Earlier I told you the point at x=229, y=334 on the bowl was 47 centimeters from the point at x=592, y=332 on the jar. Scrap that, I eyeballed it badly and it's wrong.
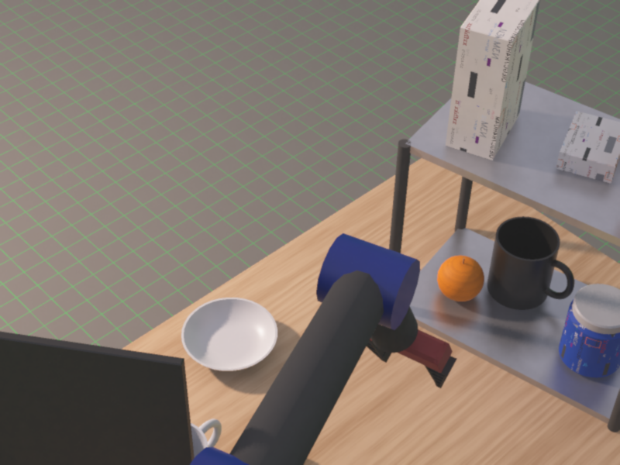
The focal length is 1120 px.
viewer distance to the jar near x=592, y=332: 142 centimeters
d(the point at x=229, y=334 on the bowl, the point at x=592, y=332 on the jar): 48 centimeters
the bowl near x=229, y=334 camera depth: 153 centimeters
